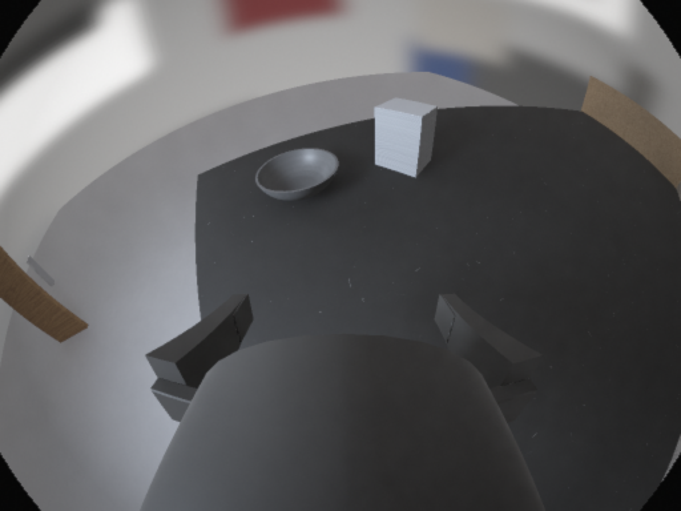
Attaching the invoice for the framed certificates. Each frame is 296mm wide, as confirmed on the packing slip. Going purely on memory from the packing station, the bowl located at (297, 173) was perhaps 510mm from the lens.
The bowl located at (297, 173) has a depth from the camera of 320mm.
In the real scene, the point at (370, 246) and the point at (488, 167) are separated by 253mm, point to point.
